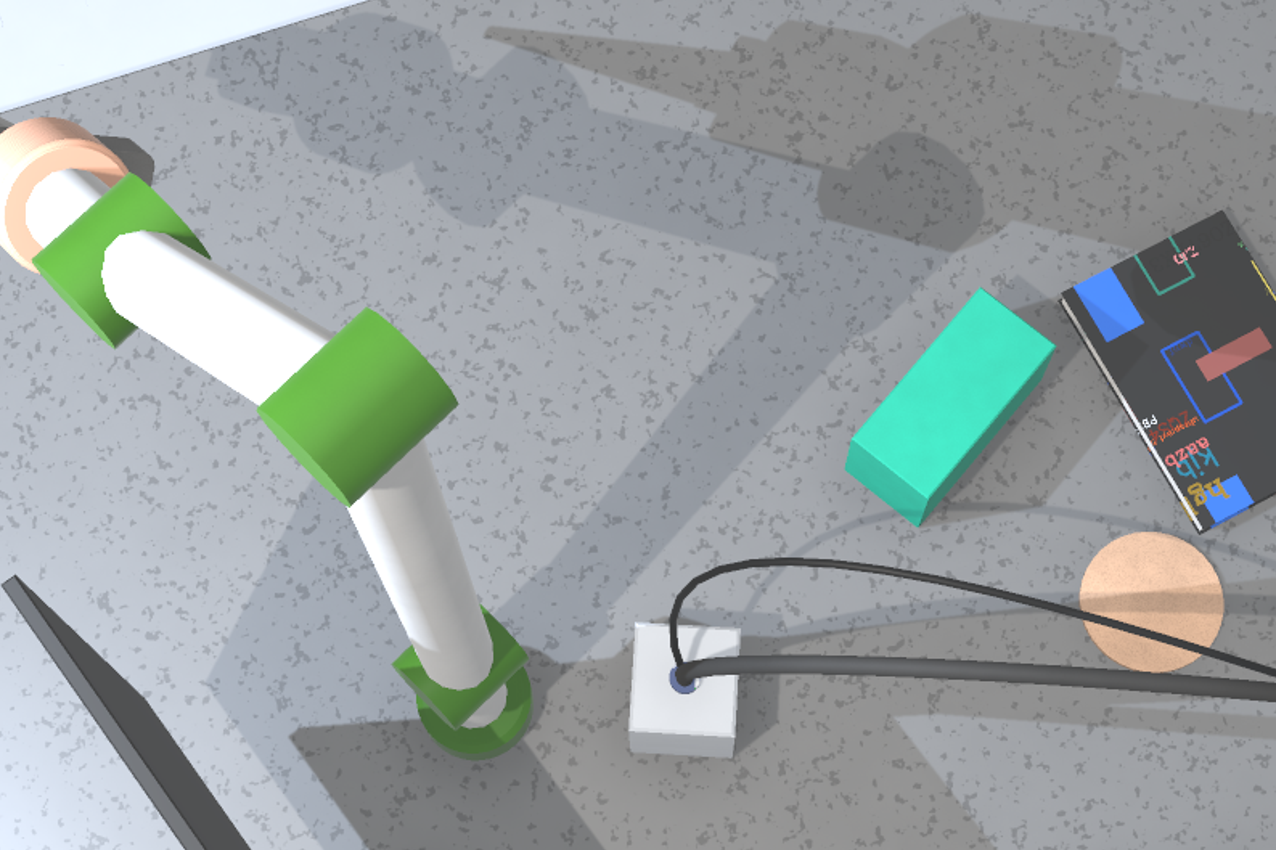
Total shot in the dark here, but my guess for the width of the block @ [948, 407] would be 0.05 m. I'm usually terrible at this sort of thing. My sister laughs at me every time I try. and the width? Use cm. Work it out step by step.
Distance ≈ 163.8 cm
Edge pixels: (908, 372), (988, 439)
Size in pixels = √((988 − 908)² + (439 − 372)²) = 104 px
Focal length ≈ 2740 px
Physical size = distance × size in pixels ÷ focal length = 163.8 × 104 ÷ 2740 = 6.2 cm
